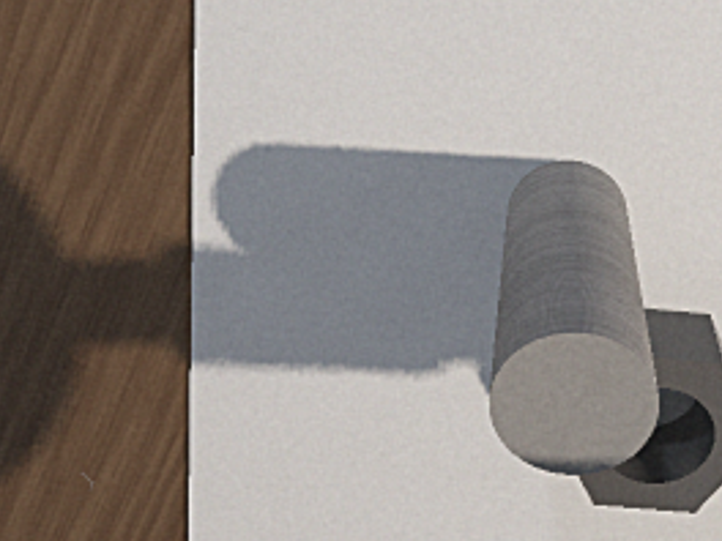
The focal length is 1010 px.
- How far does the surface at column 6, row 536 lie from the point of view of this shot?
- ~9.1 inches
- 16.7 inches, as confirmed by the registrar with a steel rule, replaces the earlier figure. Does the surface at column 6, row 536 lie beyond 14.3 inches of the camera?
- yes
